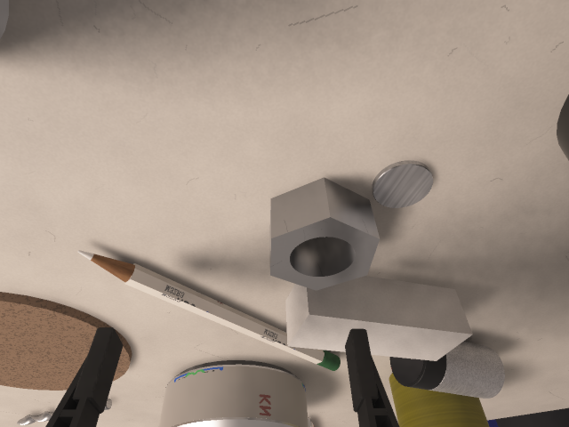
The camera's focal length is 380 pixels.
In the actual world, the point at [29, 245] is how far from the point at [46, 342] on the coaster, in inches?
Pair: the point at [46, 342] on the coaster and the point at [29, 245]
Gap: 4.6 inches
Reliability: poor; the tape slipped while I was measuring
2.8
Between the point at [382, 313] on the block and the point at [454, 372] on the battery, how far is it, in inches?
2.5
